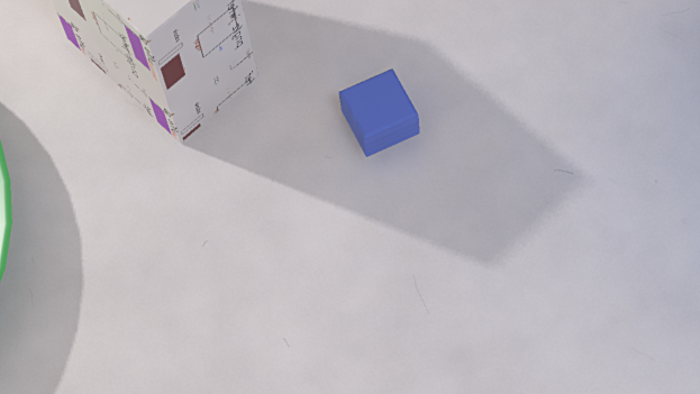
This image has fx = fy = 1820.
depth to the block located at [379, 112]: 75 centimetres.
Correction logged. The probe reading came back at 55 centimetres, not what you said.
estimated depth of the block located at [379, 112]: 55 centimetres.
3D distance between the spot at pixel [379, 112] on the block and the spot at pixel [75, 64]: 10 centimetres.
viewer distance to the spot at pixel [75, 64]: 58 centimetres.
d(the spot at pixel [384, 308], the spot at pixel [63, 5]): 13 centimetres.
